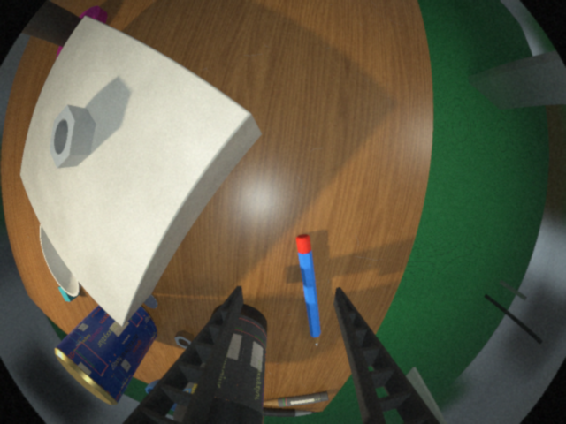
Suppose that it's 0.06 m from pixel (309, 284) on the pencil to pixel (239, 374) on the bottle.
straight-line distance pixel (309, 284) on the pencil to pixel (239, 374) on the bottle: 0.06 m
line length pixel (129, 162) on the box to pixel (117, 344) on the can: 0.11 m
